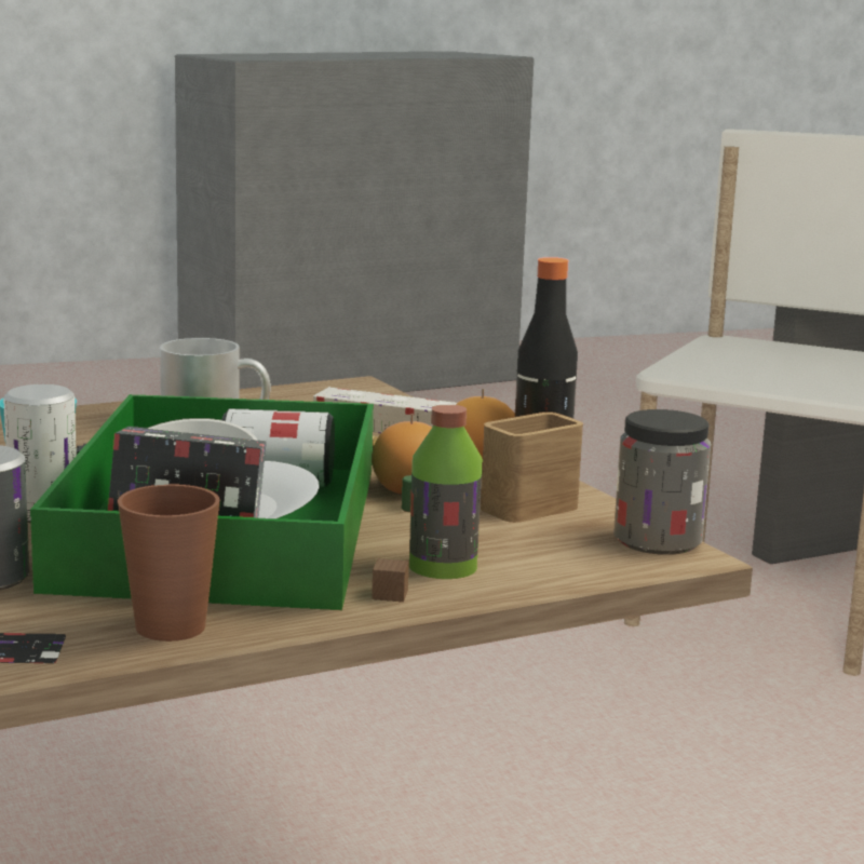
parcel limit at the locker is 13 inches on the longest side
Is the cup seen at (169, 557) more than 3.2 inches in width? No.
